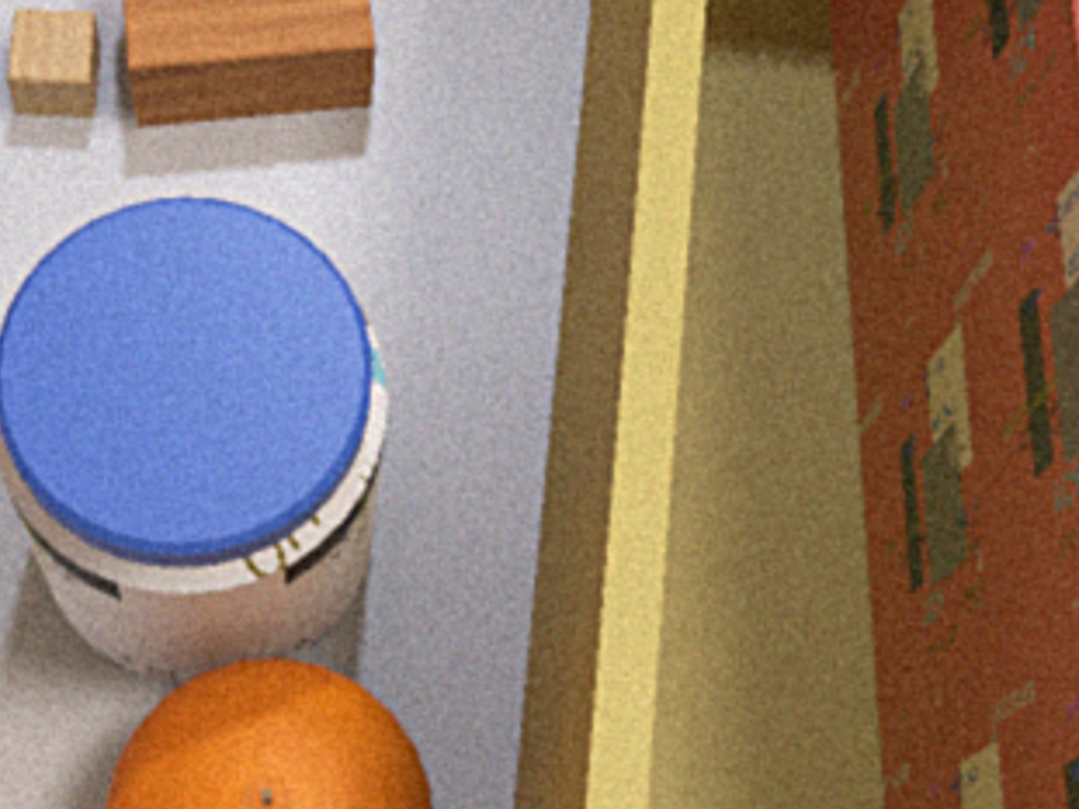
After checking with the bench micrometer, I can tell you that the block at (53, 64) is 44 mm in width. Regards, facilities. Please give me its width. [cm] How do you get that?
True size = 4.4 cm (from the question)
There's nothing to calculate: the width is 4.4 cm.
